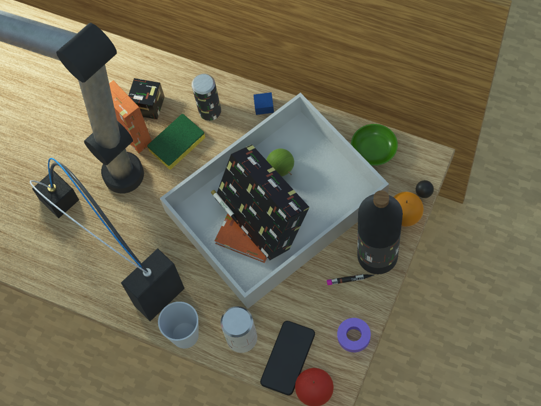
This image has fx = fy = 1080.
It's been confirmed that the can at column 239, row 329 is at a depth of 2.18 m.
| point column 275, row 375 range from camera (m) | 2.25 |
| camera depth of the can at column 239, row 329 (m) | 2.18 |
